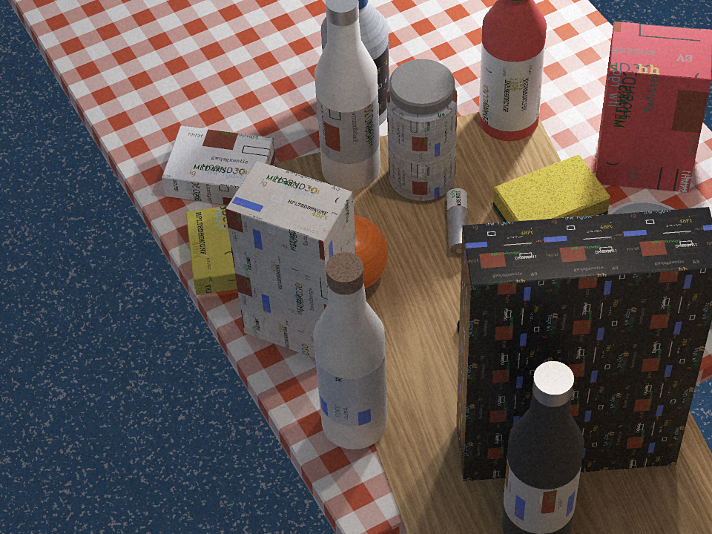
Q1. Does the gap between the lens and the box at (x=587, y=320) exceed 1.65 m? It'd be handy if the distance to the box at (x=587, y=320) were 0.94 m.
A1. No.

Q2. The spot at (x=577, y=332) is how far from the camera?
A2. 1.25 m.

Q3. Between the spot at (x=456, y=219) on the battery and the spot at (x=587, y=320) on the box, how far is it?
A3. 0.36 m.

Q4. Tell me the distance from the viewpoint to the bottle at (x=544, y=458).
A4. 1.25 m.

